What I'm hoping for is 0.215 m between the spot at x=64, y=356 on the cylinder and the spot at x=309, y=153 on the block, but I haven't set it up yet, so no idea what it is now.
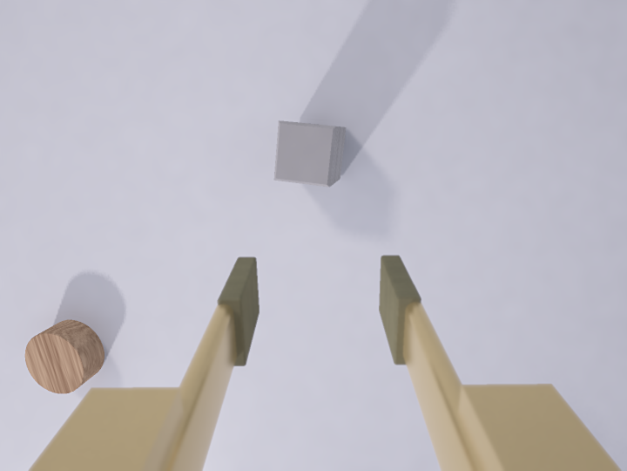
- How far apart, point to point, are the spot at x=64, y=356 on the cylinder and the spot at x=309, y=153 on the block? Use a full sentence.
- The straight-line distance between the spot at x=64, y=356 on the cylinder and the spot at x=309, y=153 on the block is 0.22 m.
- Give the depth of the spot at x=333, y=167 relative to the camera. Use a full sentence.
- The spot at x=333, y=167 is at a depth of 0.219 m.
